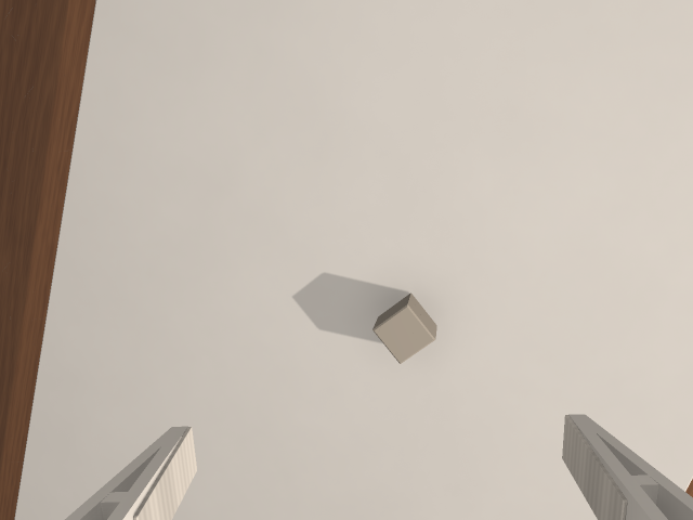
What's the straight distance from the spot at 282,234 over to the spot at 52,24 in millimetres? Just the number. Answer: 941
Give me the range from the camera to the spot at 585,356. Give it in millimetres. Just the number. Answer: 381
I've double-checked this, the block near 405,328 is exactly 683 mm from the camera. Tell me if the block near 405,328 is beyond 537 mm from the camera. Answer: yep
